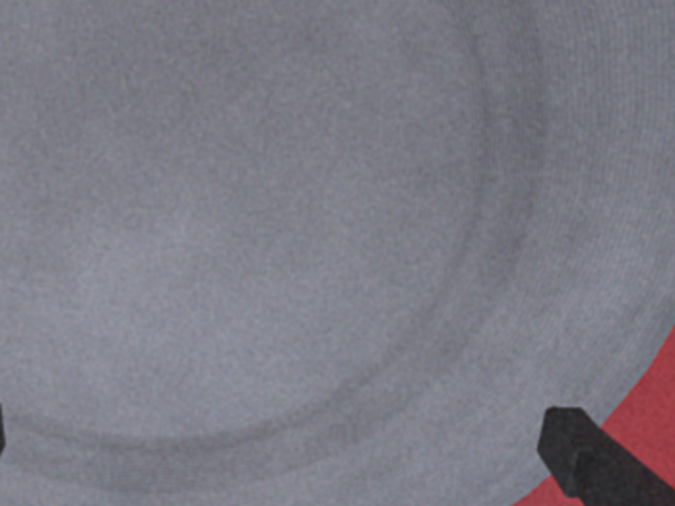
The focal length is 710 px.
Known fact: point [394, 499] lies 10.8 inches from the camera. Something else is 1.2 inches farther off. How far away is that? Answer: 12 inches.
